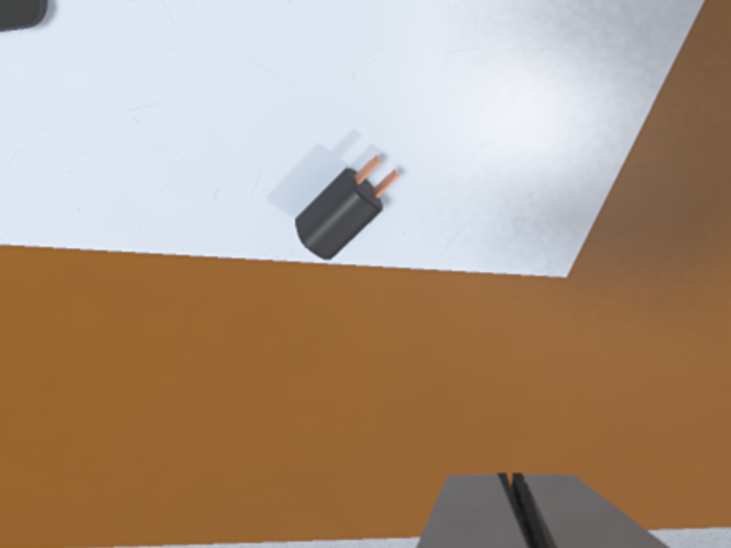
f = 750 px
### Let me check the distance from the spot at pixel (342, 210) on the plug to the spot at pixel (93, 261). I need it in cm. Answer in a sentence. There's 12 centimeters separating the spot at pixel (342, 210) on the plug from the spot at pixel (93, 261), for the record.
A string stretched from the spot at pixel (342, 210) on the plug to the spot at pixel (93, 261) would measure 12cm.

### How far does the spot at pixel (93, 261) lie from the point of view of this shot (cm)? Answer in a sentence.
The depth of the spot at pixel (93, 261) is 34.4cm.

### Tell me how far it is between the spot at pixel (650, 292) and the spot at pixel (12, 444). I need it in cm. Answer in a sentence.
In the real scene, the spot at pixel (650, 292) and the spot at pixel (12, 444) are separated by 37.1cm, point to point.

